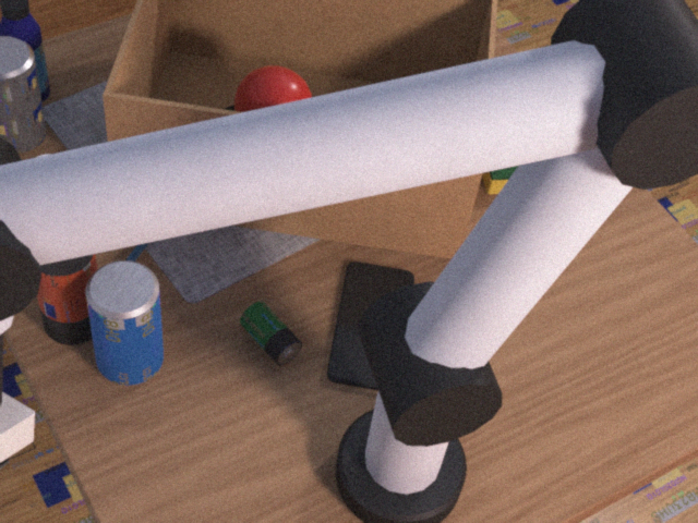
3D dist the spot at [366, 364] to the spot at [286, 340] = 8.6 cm
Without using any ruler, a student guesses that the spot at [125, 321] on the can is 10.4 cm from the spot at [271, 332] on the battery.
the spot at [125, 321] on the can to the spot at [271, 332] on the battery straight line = 16.3 cm
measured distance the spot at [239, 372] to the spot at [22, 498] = 86 cm
